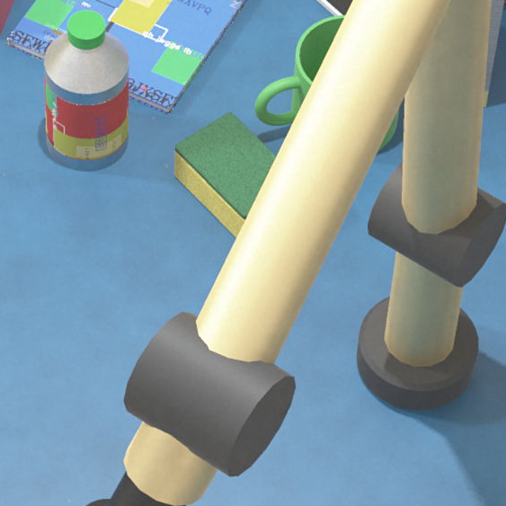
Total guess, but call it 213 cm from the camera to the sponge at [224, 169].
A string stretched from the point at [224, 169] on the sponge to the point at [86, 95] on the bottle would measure 13 cm.
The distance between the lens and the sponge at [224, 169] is 228 cm.
